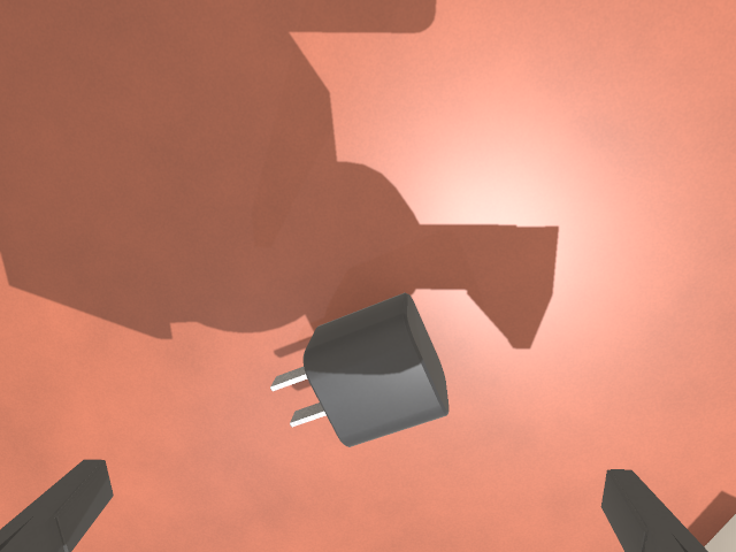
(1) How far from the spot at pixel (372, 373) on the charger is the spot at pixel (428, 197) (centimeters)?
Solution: 5
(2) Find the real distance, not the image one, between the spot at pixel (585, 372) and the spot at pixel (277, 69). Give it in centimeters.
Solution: 12
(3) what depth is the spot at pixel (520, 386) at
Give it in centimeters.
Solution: 15
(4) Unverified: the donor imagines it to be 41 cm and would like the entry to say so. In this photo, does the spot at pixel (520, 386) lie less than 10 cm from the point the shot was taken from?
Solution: No.
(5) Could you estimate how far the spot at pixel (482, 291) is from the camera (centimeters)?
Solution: 14
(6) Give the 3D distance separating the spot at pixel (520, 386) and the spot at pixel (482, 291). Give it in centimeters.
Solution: 3
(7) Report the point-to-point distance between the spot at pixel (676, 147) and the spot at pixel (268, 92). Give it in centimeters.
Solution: 11
